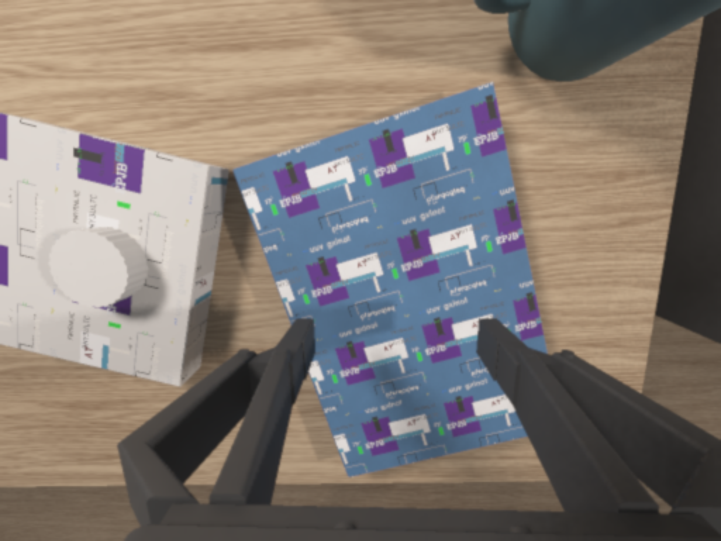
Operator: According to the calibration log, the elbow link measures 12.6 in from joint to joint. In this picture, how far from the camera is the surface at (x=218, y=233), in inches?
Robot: 9.5
